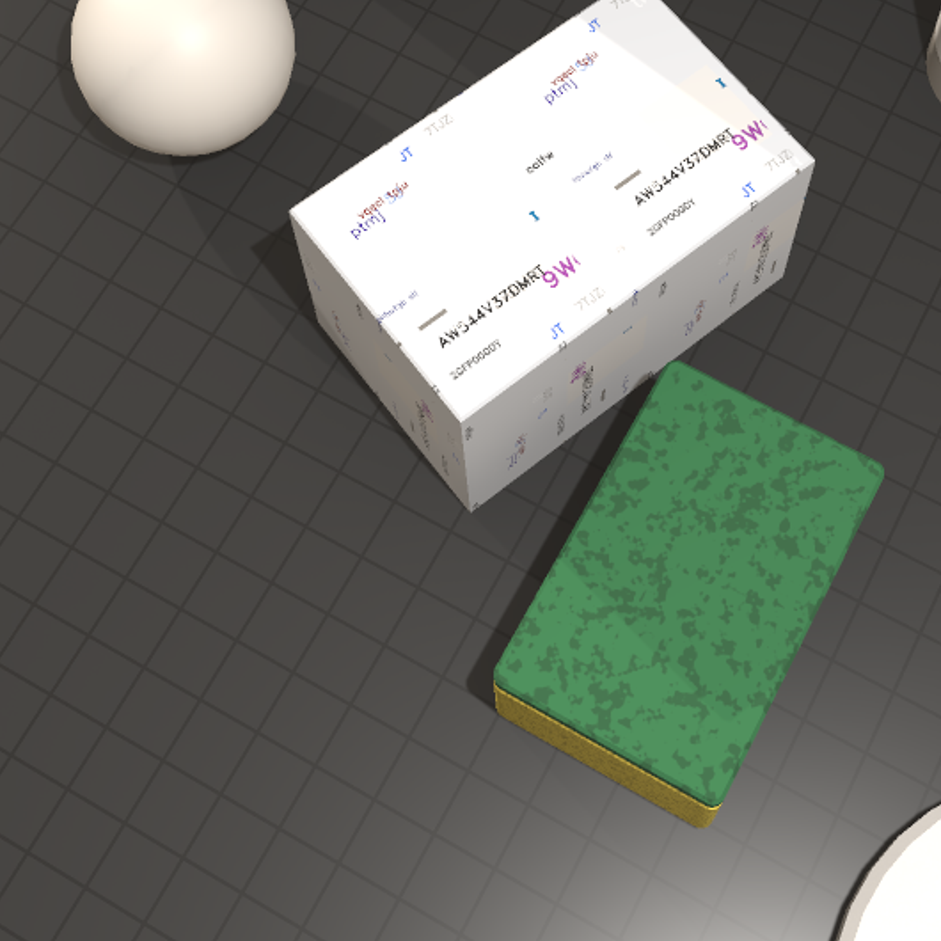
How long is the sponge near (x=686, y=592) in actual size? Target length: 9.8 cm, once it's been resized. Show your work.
Depth ≈ 47.9 cm
Opposite edges: (593, 766), (774, 410)
Size in the image = √((774 - 593)² + (766 - 410)²) = 399 px
Focal length ≈ 1920 px
Physical size = depth · size in the image / focal length = 47.9 · 399 / 1920 = 10.0 cm
